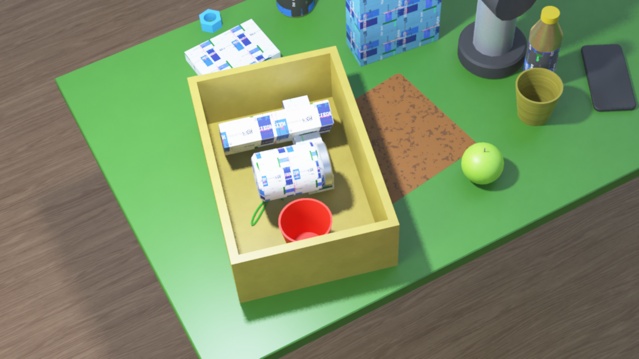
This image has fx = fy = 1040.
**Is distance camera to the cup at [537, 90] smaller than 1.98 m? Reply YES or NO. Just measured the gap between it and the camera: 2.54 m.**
NO.

